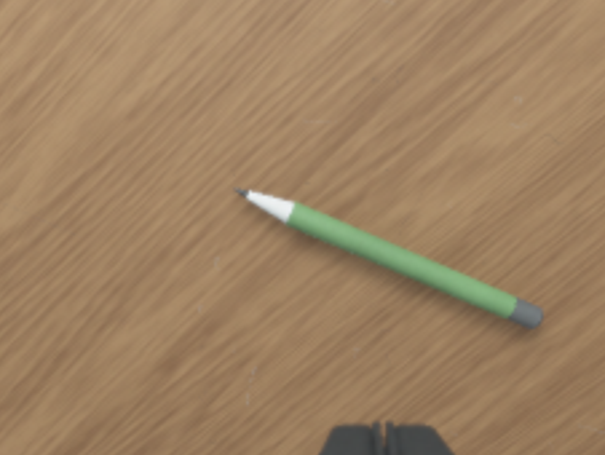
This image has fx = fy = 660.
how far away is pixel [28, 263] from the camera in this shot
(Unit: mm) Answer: Around 196 millimetres
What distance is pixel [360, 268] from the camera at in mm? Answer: Around 193 millimetres
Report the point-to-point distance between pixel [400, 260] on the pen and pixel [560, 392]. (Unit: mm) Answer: Around 69 millimetres
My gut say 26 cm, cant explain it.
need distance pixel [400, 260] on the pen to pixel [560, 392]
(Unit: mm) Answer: Around 69 millimetres
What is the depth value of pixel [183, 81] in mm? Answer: Around 183 millimetres
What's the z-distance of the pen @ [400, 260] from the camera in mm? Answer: Around 185 millimetres
